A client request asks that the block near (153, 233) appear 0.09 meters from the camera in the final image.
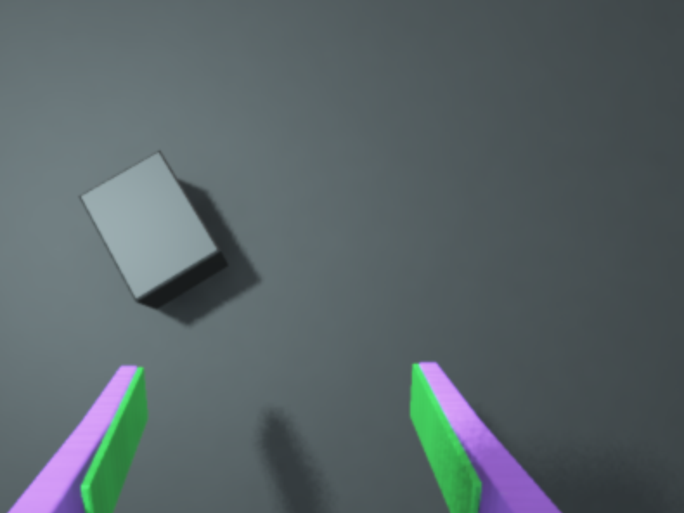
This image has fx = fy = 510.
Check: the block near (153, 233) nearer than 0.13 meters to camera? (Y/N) N.
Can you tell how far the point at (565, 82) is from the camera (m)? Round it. Approx. 0.23 meters.
